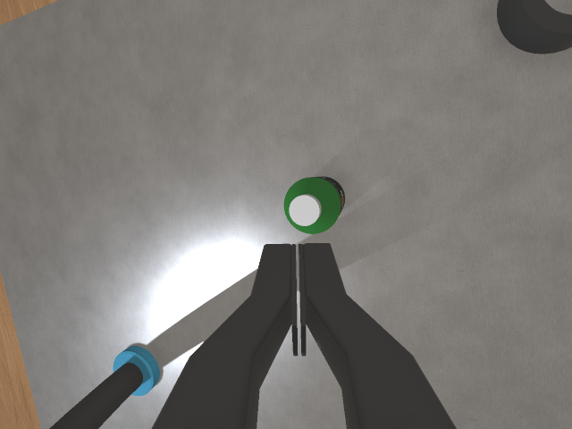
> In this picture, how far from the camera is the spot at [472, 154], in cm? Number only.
34.5
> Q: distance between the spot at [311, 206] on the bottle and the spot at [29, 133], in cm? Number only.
58.4
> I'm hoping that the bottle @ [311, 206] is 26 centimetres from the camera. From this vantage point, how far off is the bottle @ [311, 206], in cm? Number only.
26.7
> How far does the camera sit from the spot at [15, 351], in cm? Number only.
192.7
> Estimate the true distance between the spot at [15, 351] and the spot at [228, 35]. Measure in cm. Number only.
263.6
